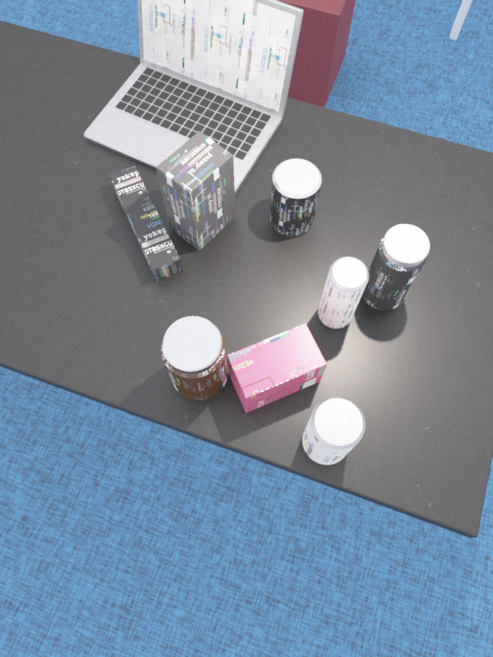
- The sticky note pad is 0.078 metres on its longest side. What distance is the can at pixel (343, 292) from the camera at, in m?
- 0.722 metres
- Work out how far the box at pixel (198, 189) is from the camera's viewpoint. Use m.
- 0.762 metres
